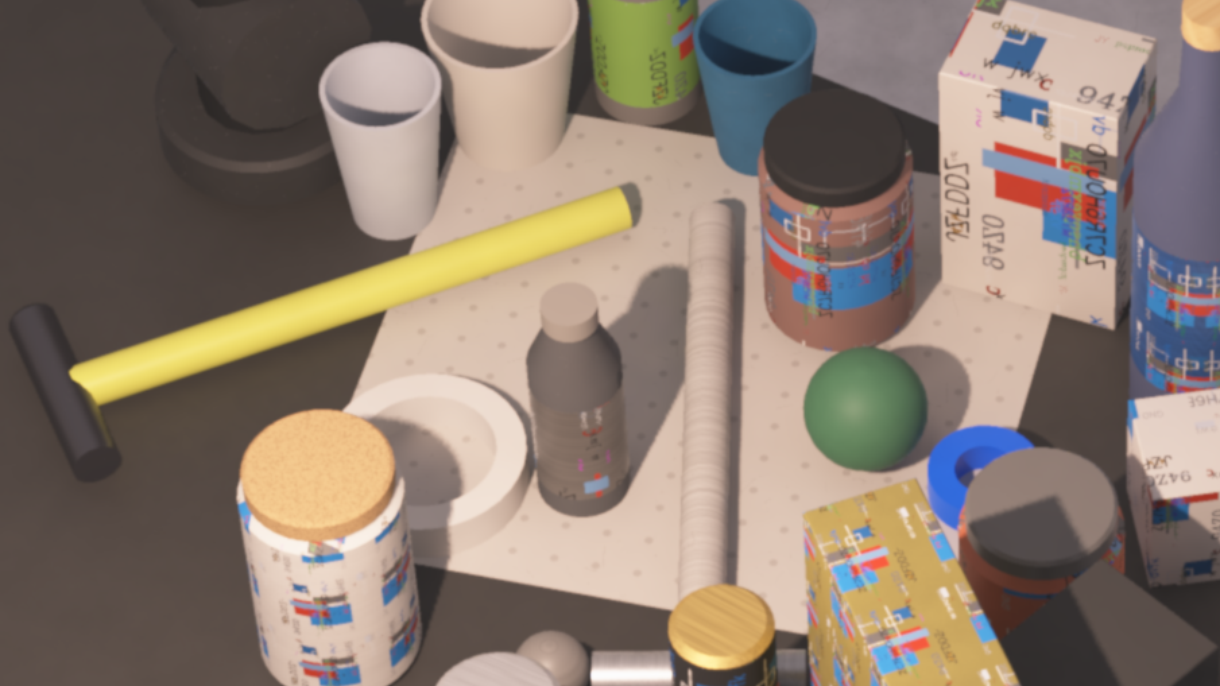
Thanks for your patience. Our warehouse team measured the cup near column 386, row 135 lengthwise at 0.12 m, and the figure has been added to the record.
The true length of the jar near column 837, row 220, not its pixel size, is 0.16 m.
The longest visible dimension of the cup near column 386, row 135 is 0.12 m.
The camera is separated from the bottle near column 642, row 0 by 3.62 m.
